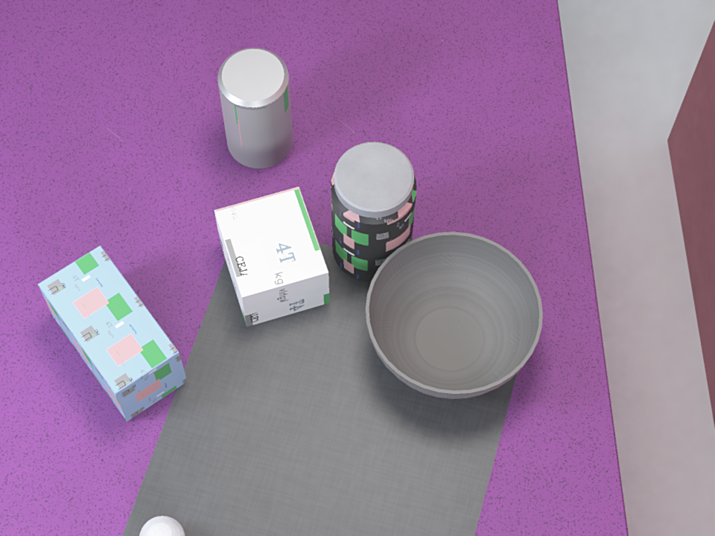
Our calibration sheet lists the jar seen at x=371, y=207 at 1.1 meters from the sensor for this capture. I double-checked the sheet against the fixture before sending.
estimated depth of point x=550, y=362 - 1.2 meters
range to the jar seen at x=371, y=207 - 1.1 meters
